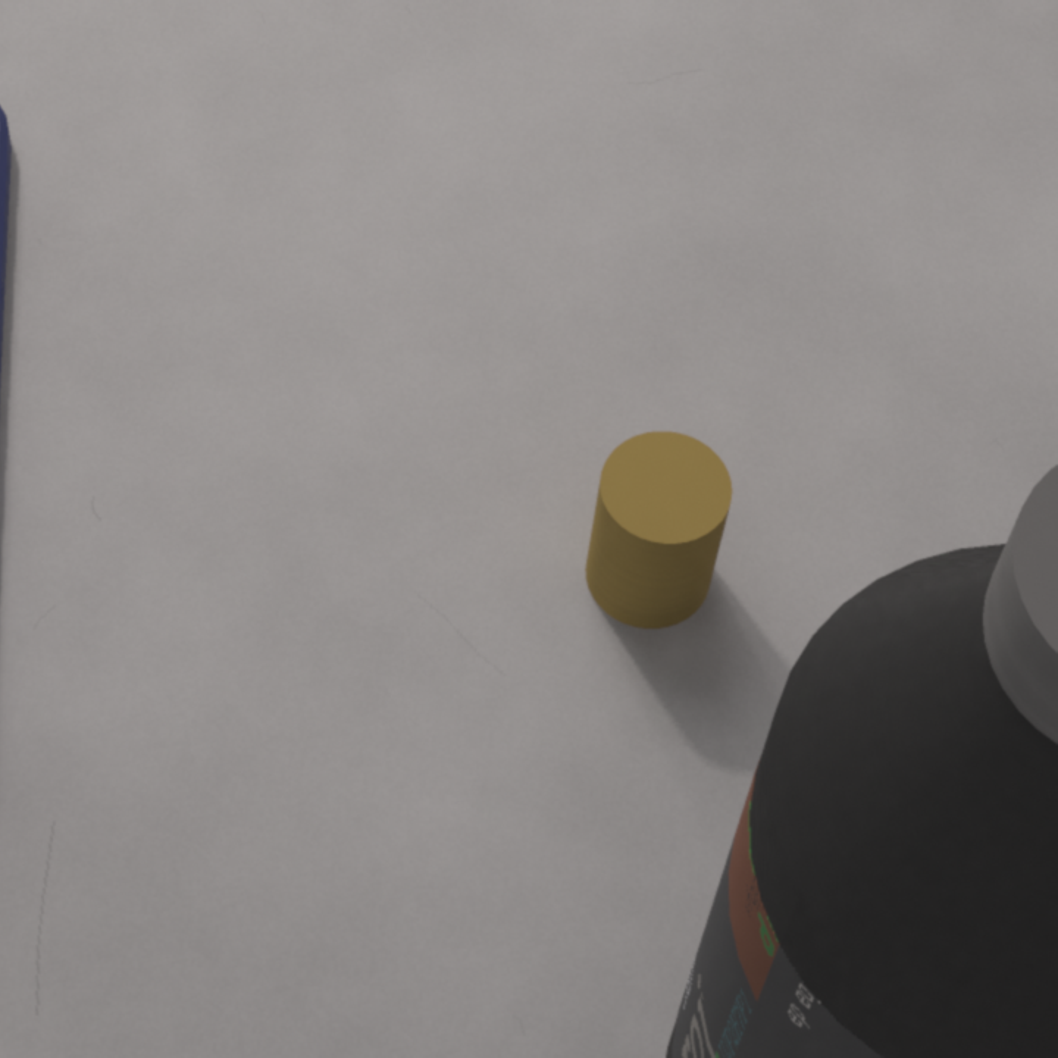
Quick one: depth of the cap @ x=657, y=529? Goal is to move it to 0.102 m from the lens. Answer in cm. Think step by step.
Physical size ≈ 3.3 cm
Edge pixels: (642, 628), (675, 432)
Apparent size = √((675 - 642)² + (628 - 432)²) = 199 px
Focal length ≈ 2620 px
Distance = focal length · physical size / apparent size = 2620 · 3.3 / 199 = 43.4 cm
